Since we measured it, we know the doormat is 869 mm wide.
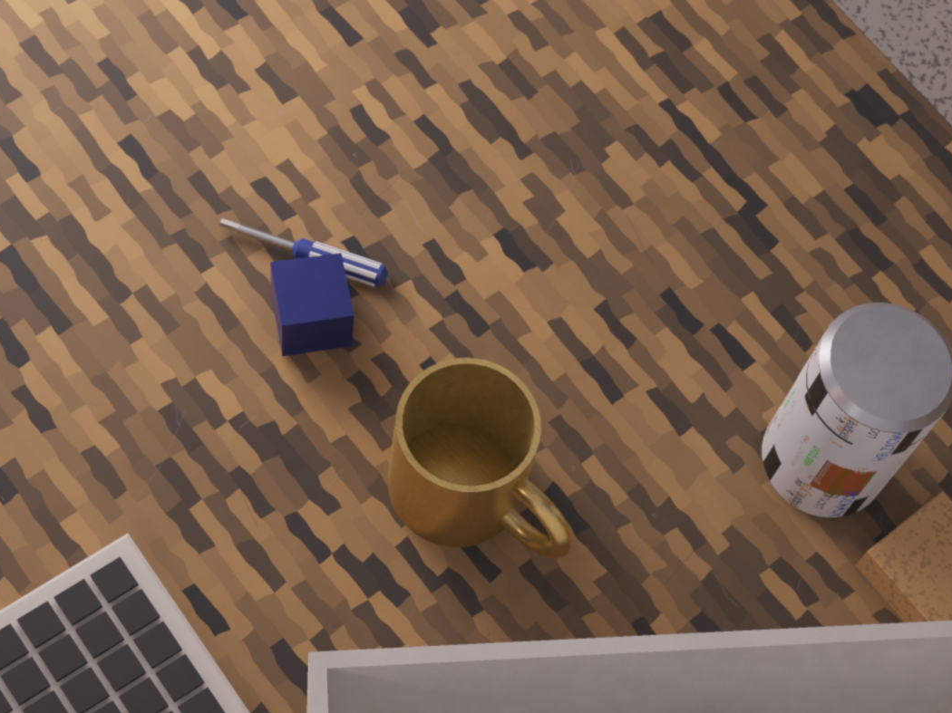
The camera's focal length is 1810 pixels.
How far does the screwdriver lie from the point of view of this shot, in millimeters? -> 939 mm
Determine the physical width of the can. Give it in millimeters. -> 63 mm
